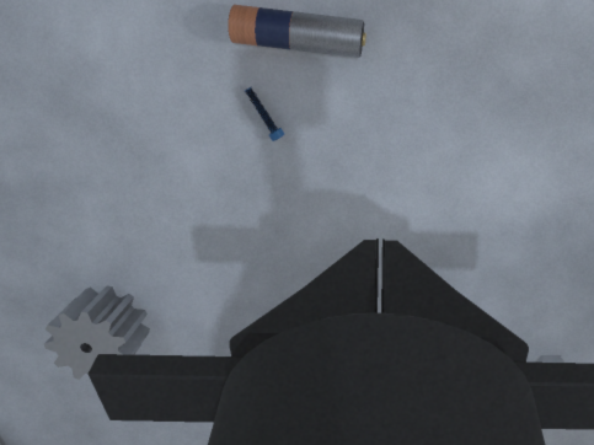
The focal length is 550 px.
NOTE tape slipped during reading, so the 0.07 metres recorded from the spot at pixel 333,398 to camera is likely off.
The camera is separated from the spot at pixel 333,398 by 0.086 metres.
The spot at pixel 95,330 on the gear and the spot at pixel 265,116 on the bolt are 0.126 metres apart.
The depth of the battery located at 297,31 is 0.205 metres.
